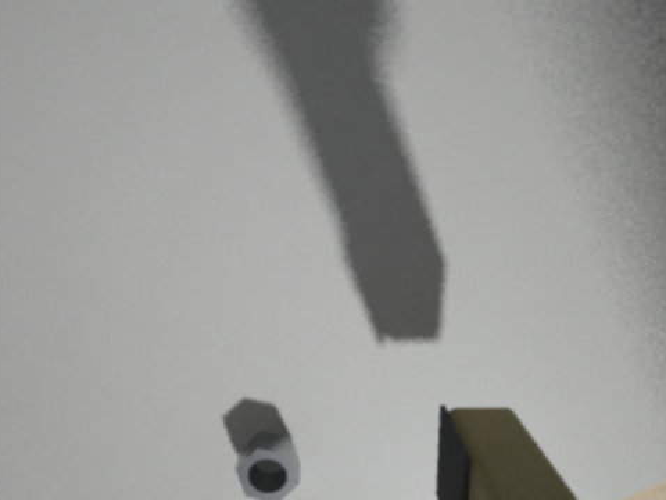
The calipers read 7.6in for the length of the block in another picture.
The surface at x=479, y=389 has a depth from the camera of 4.5in.
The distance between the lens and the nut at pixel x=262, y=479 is 4.5in.
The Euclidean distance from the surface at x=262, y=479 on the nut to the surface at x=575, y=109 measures 4.1in.
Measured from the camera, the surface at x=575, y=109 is 3.9in away.
